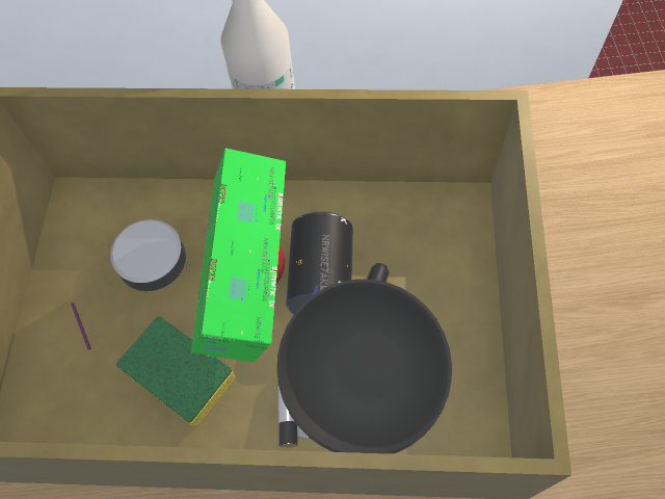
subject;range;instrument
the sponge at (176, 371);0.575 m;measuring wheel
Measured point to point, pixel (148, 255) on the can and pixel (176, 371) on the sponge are 0.114 m apart.
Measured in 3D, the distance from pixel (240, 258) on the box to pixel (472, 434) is 0.241 m.
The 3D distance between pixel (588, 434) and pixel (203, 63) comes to 0.714 m.
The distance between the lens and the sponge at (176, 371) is 0.575 m.
